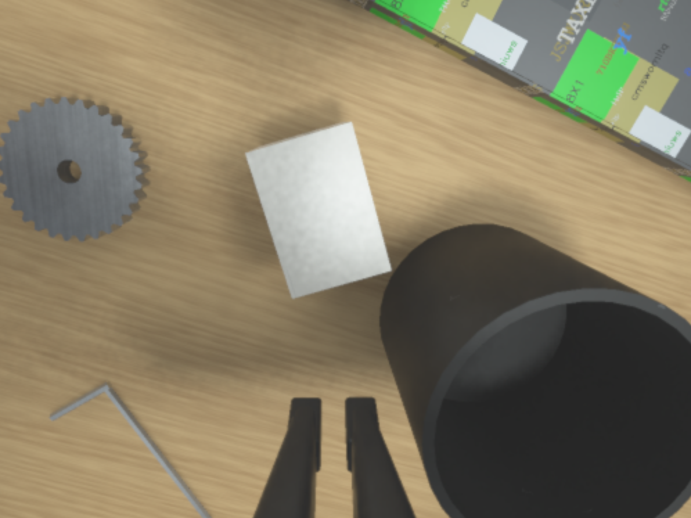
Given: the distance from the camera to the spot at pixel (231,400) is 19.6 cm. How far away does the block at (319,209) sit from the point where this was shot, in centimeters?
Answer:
13.7
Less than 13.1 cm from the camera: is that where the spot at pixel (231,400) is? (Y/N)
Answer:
N
